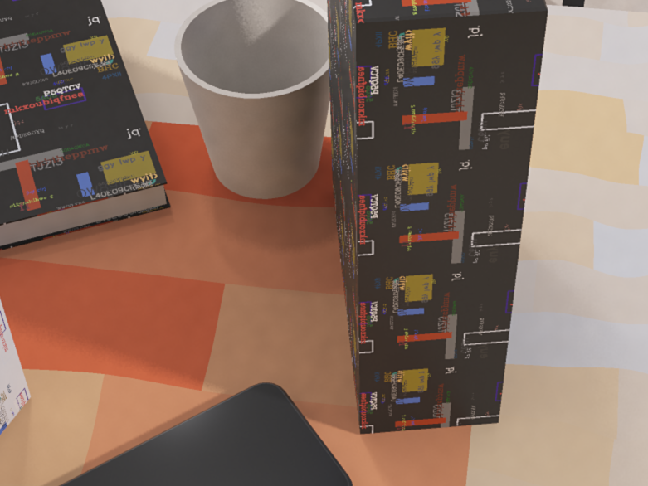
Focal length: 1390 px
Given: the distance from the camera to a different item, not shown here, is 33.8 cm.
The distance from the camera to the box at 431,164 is 46.4 cm.
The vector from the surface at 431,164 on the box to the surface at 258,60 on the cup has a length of 23.5 cm.
